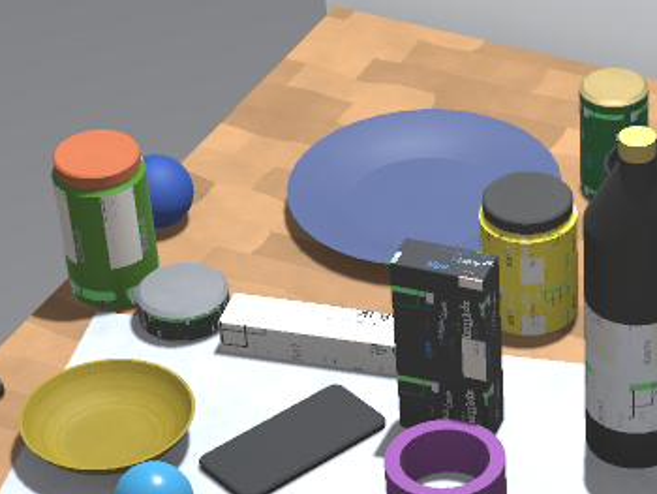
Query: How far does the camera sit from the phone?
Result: 2.27 meters or so.
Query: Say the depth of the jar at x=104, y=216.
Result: Its depth is about 2.36 meters.
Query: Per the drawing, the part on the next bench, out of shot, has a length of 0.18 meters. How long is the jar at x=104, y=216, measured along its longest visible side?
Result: I'd put the jar at x=104, y=216 at 0.16 meters.
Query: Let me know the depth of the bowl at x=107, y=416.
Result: 2.31 meters from the camera.
